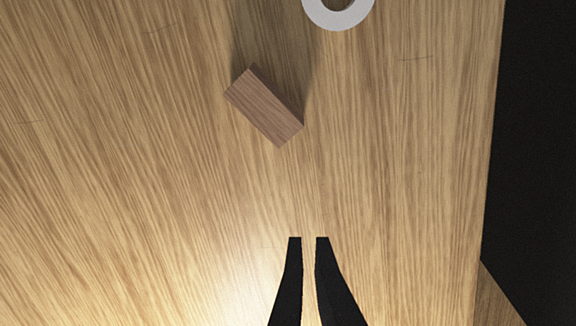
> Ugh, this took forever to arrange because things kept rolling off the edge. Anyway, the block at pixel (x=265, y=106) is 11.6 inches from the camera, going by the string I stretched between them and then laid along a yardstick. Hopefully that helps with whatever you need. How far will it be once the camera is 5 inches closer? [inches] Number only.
6.6
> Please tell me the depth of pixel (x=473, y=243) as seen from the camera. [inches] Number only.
15.7
